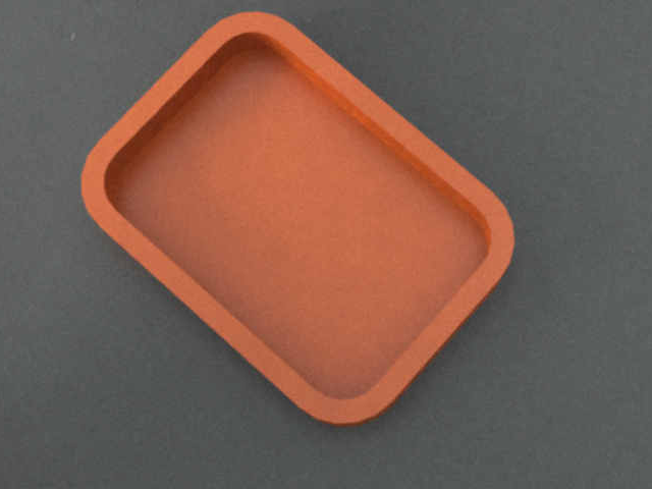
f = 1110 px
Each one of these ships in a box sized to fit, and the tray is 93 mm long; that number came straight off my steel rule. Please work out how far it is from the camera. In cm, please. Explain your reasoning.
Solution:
Physical size: about 9.3 cm (from the question)
Endpoints: (156, 82), (444, 343)
Size in pixels = sqrt((444 - 156)^2 + (343 - 82)^2) = 389 px
Depth = focal length * physical size / size in pixels = 1110 * 9.3 / 389 = 26.5 cm
